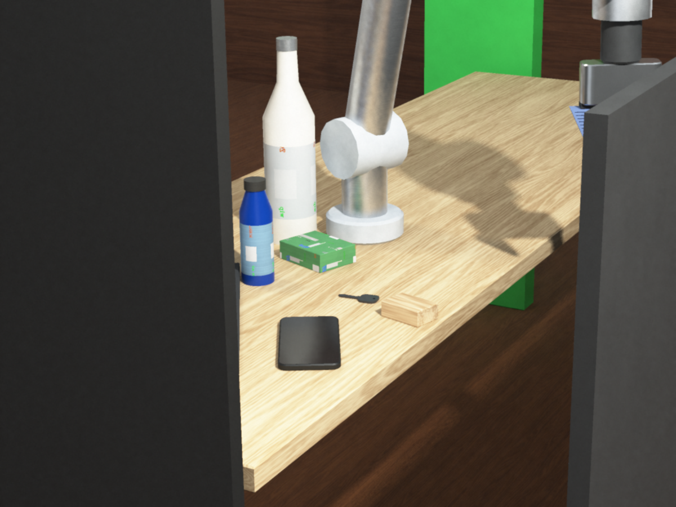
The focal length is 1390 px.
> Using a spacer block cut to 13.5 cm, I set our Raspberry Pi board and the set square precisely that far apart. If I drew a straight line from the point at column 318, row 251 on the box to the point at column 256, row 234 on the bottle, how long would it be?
11.2 cm.
